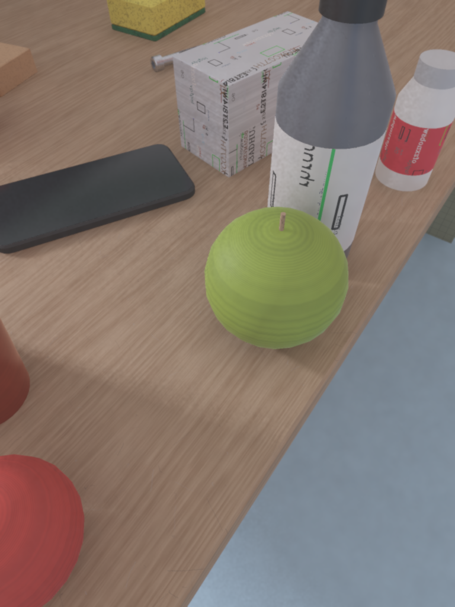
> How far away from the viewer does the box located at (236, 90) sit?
approx. 12.5 inches
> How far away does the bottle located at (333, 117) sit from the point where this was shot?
approx. 8.5 inches
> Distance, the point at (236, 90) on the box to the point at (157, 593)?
approx. 12 inches
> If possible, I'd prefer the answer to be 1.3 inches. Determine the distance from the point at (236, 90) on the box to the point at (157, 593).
approx. 12 inches
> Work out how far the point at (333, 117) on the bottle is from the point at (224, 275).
approx. 3.7 inches
